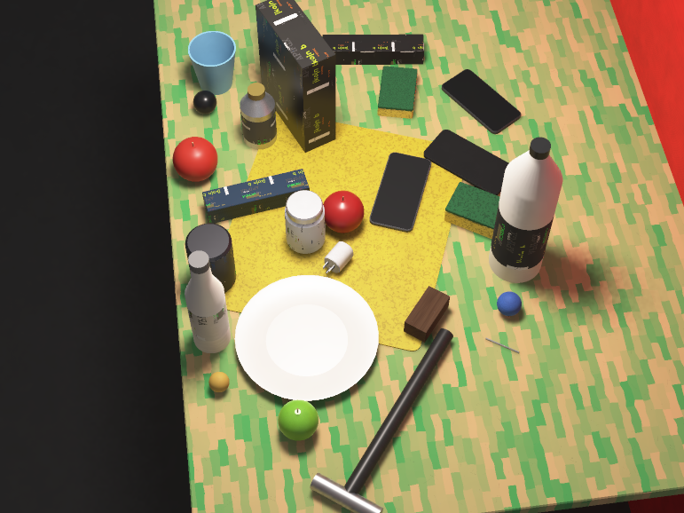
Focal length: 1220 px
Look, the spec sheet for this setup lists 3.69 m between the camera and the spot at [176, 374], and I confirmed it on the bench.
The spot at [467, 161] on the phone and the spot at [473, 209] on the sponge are 0.16 m apart.
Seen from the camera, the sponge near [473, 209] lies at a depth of 2.7 m.
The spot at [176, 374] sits 3.69 m from the camera.
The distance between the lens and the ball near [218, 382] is 2.48 m.
